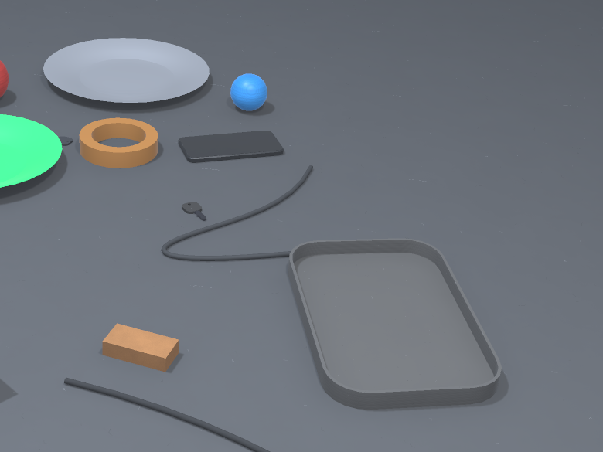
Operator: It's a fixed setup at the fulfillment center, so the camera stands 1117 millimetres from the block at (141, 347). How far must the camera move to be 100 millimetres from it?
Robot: 1017 millimetres
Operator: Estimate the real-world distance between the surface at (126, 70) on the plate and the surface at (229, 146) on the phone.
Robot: about 313 millimetres
